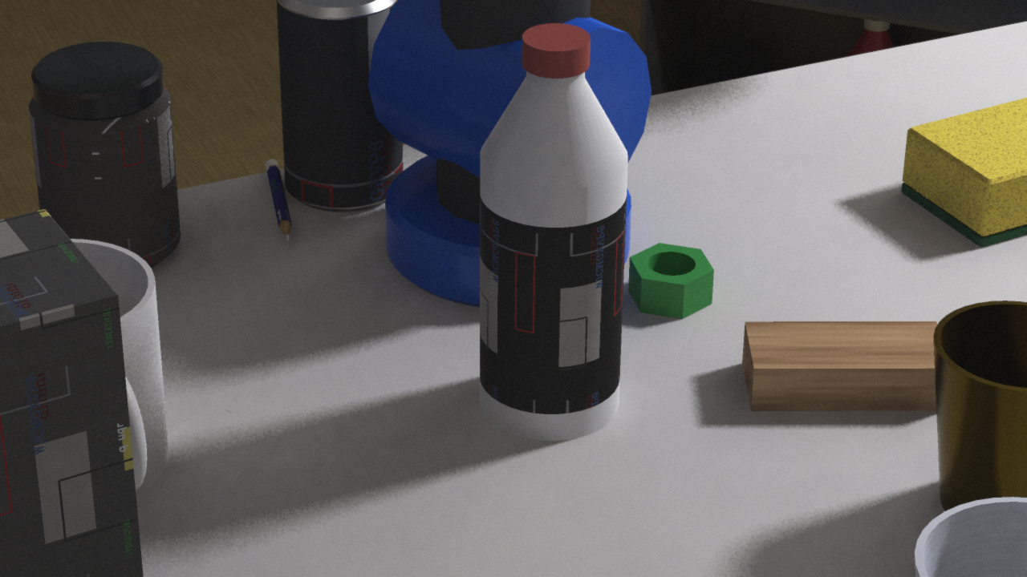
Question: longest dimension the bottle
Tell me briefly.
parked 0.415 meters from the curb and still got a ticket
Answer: The span of the bottle along its longest direction is 0.198 meters.

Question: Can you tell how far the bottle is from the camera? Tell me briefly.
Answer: Measured from the camera, the bottle is 1.051 meters away.

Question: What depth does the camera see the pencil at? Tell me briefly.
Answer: In camera coordinates, the pencil has a depth of 1.294 meters.

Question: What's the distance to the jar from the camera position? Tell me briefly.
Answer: Along the camera's viewing axis, the jar is 1.185 meters out.

